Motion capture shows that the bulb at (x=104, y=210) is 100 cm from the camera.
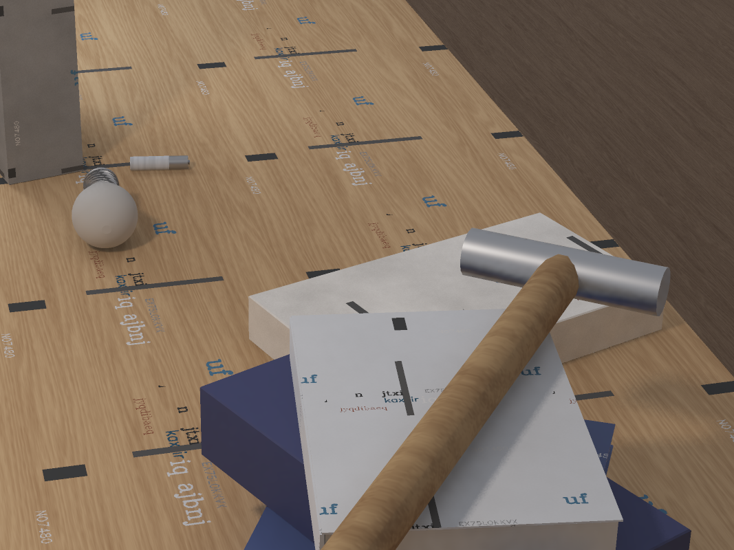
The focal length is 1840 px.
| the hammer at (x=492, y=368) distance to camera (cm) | 70.2 |
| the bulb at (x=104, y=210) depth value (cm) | 100 |
